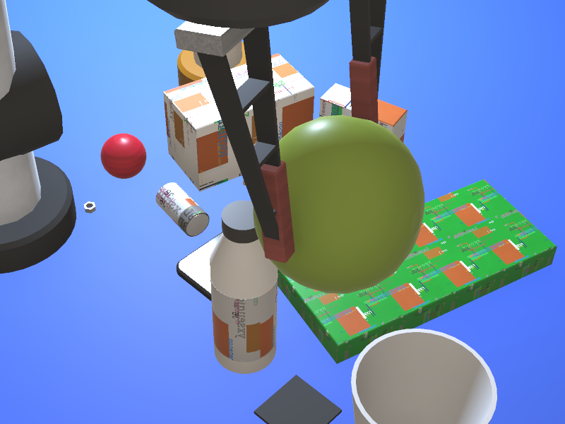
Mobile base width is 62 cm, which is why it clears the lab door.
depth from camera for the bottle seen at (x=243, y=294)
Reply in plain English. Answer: The depth is 67.4 cm.
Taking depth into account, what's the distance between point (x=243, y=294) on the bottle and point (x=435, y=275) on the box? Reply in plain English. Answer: Around 19.1 cm.
